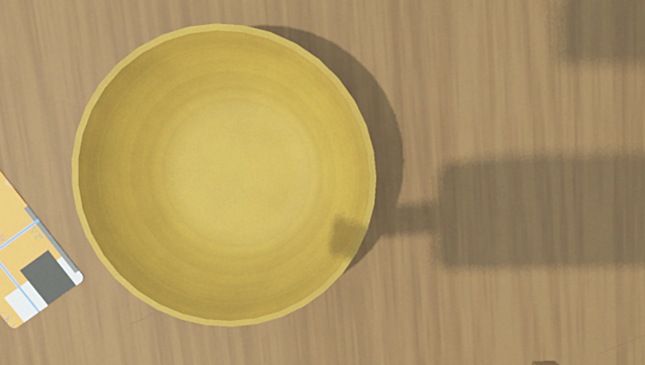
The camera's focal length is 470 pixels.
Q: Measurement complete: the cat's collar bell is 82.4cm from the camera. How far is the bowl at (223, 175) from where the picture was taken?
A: Estimated at 26.3cm.
